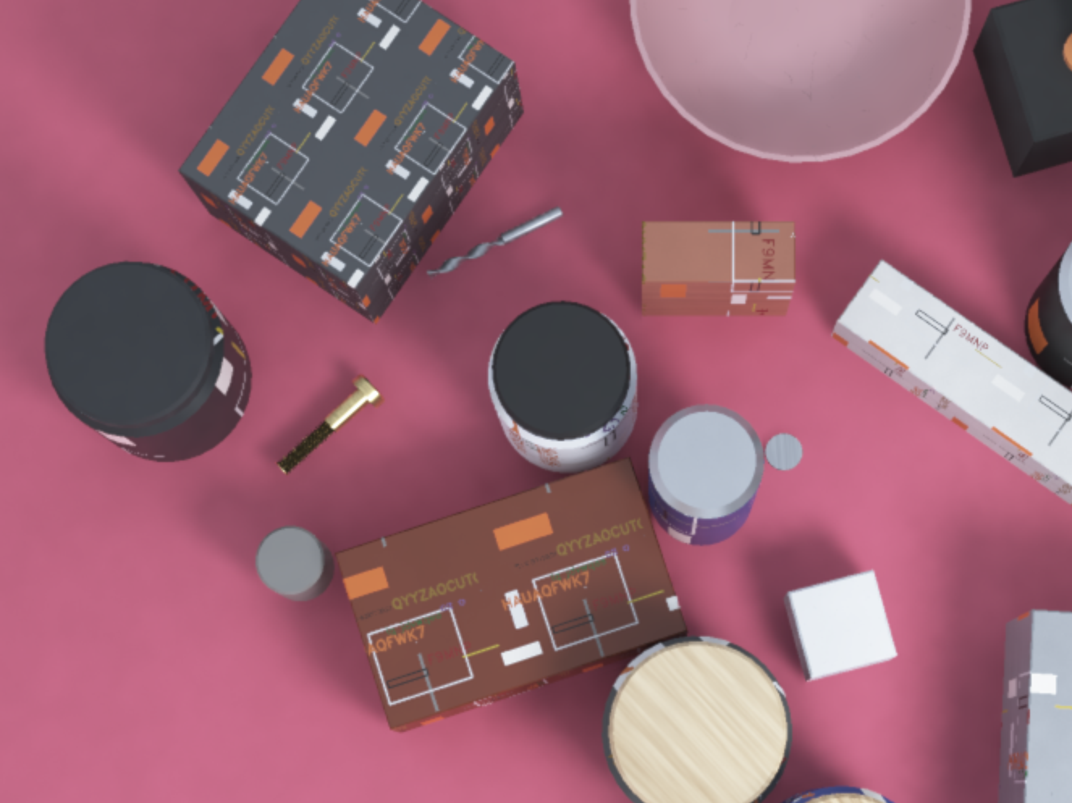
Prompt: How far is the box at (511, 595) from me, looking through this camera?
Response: 127 centimetres.

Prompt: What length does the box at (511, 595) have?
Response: 15 centimetres.

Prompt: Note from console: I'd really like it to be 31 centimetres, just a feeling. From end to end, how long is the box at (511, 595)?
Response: 15 centimetres.

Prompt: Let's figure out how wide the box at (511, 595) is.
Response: 9 centimetres.

